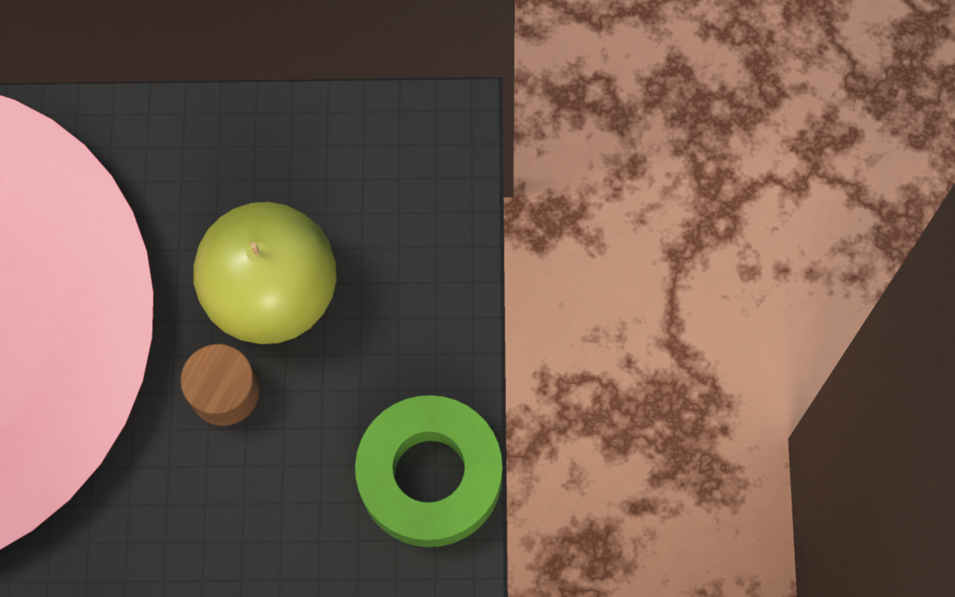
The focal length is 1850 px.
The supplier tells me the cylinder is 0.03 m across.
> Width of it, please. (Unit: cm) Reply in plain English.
3cm, as you mentioned.
